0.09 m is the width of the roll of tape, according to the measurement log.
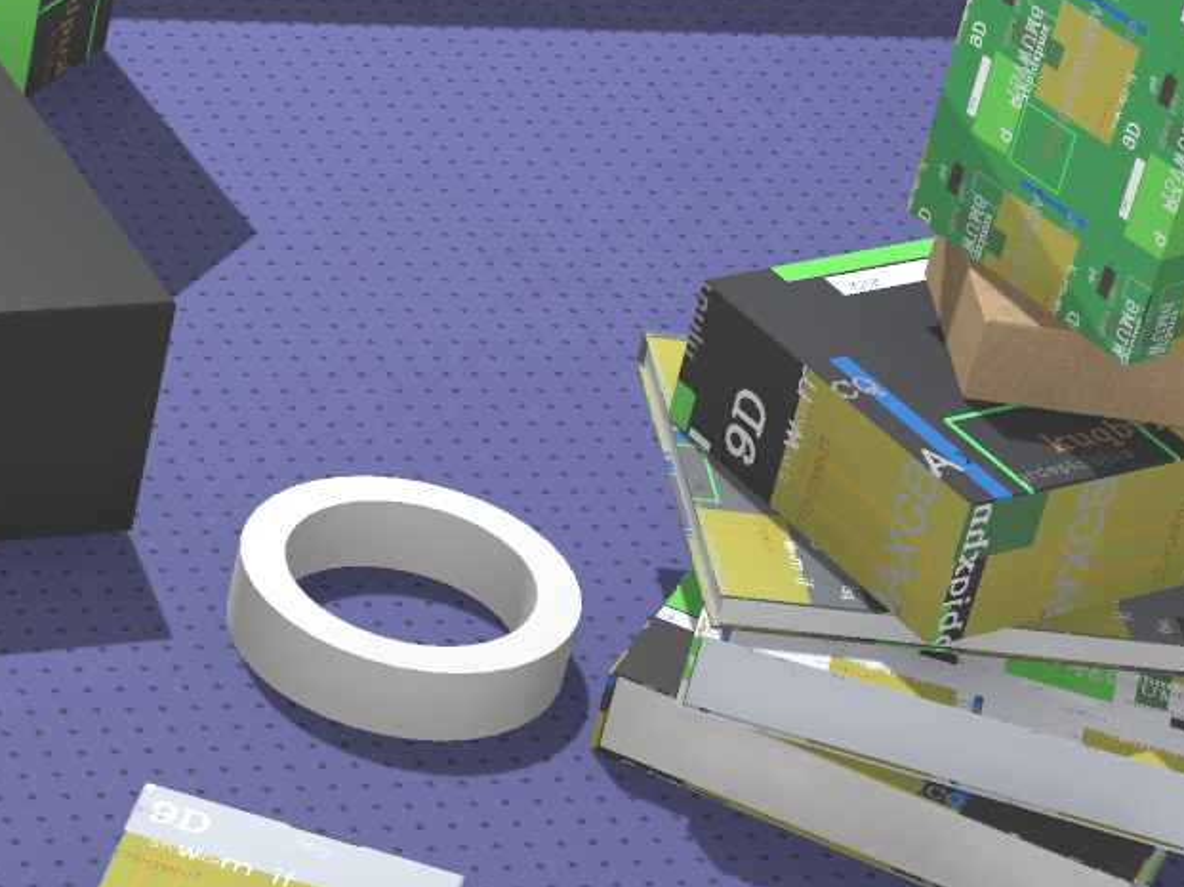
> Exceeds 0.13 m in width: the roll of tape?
No.
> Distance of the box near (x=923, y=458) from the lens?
It's 1.22 m away.
